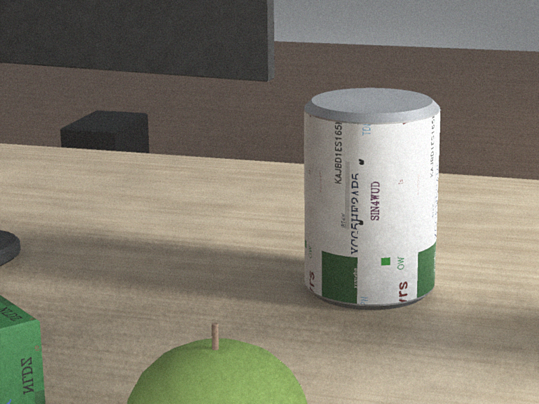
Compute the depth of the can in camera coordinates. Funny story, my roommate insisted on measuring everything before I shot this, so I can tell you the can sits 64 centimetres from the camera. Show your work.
Depth ~ 64.0 cm (from the question)
Answer: 64.0 cm
